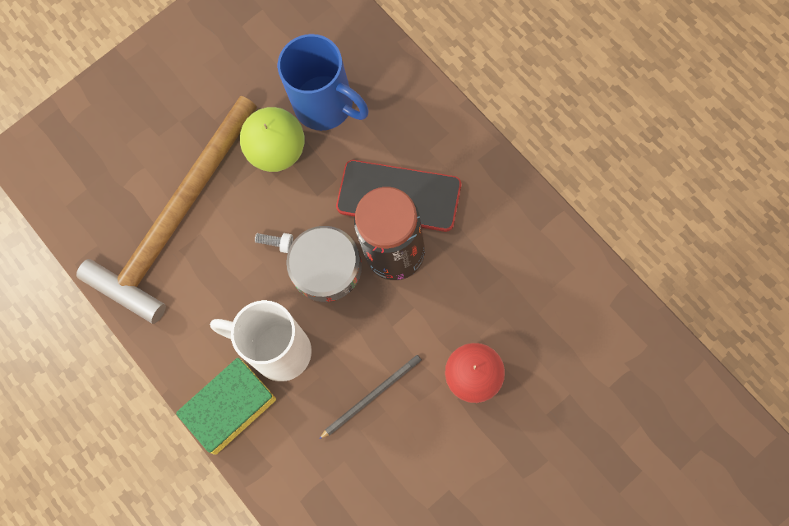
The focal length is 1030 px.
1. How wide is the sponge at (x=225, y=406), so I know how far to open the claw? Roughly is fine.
7 cm
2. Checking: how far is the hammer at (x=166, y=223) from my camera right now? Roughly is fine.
123 cm
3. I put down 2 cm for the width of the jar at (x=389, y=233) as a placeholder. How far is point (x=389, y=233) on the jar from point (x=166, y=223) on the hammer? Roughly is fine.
30 cm
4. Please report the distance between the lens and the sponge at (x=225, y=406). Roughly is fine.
116 cm
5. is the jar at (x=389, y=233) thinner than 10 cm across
yes
